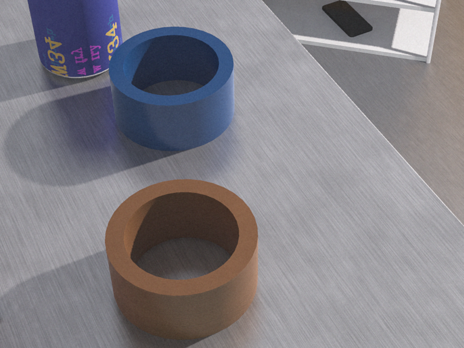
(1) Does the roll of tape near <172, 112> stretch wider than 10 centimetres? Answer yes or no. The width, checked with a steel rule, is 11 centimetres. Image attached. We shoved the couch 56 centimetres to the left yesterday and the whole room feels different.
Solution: Yes
